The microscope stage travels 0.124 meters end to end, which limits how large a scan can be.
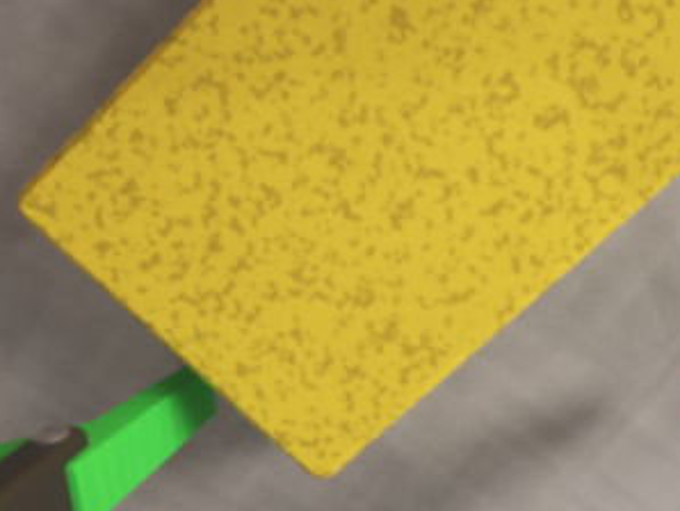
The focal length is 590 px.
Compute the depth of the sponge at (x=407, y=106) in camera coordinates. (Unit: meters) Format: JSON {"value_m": 0.092}
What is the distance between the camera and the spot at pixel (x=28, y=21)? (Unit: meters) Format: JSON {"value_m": 0.132}
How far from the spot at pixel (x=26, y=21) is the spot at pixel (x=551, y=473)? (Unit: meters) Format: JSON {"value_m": 0.139}
